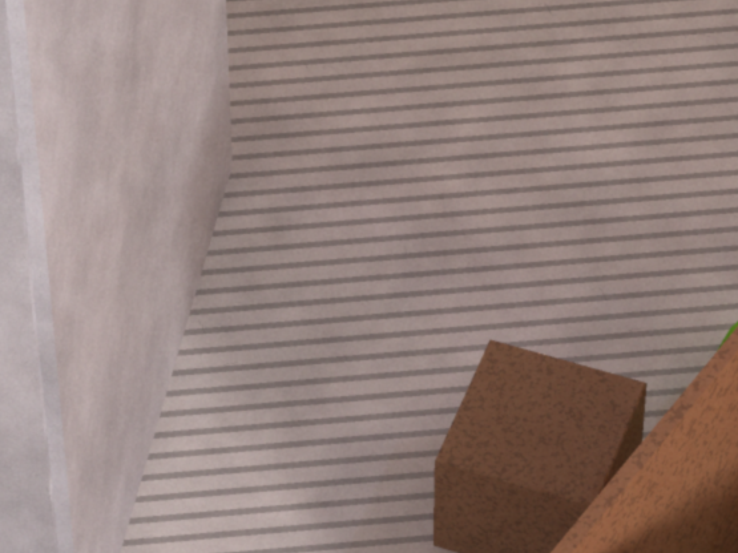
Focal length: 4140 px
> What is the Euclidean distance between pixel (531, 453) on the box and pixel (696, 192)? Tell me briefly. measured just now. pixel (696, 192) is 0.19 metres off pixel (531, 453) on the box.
0.19 metres
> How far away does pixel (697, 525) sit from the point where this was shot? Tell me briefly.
The depth is 1.41 metres.
